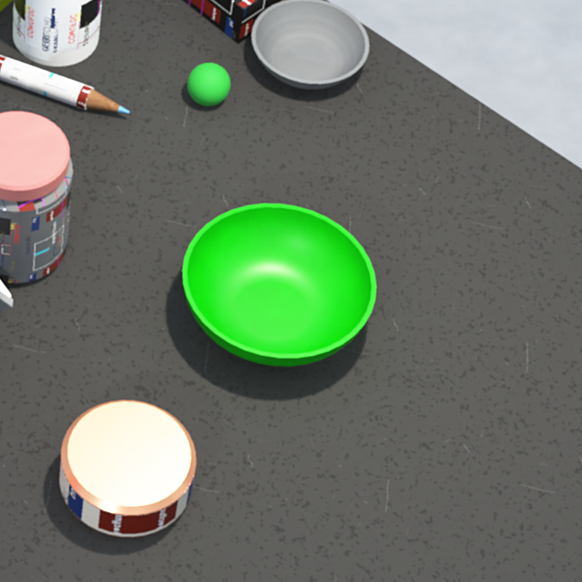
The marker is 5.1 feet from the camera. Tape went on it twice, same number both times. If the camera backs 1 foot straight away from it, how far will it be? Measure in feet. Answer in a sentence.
Going by the figure you gave, it's 6.1 feet.
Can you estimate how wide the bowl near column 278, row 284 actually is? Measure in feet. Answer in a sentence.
Width-wise, the bowl near column 278, row 284 comes in at 0.4 feet.
